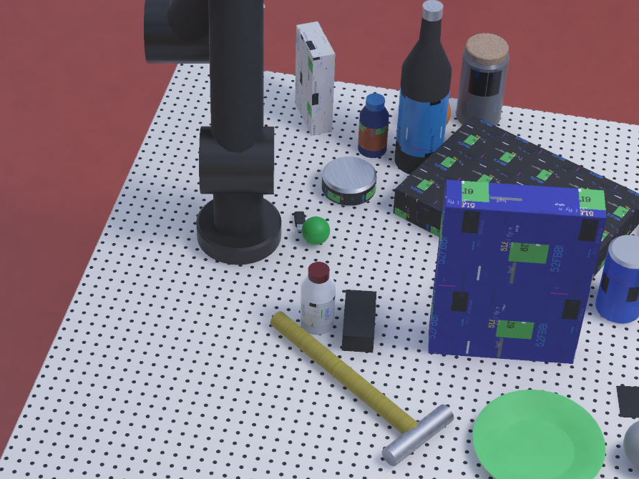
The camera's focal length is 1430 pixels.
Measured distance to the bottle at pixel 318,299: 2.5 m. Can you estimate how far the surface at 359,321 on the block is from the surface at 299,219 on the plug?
The Euclidean distance from the surface at 299,219 on the plug to the surface at 359,321 on the block measures 0.31 m.
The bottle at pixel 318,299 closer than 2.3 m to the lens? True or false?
false
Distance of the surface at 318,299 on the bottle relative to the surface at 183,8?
From the surface at 318,299 on the bottle to the surface at 183,8 it is 0.56 m.
